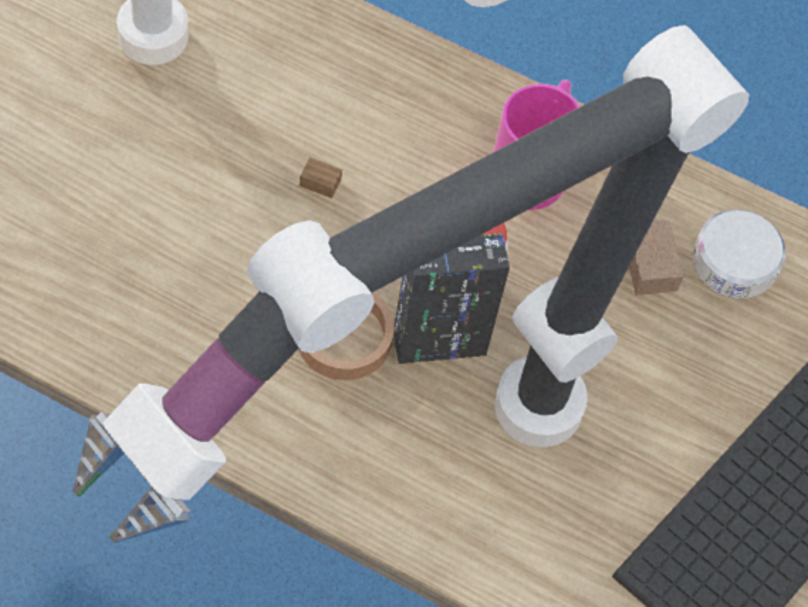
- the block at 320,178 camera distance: 1.94 metres
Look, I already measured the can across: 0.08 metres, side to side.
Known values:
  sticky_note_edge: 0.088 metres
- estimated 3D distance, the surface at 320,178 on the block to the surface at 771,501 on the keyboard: 0.51 metres
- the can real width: 0.08 metres
